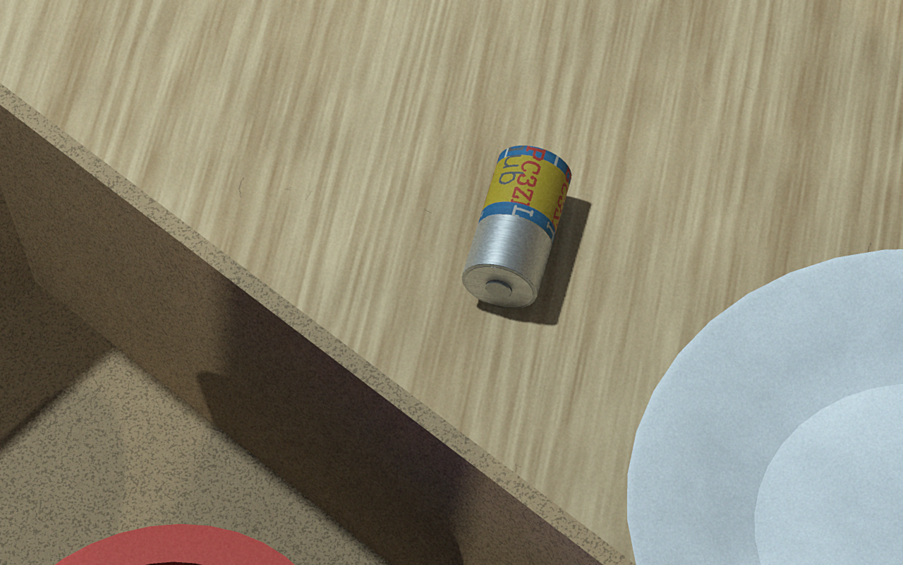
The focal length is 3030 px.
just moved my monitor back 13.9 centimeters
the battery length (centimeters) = 5.6
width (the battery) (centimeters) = 2.6
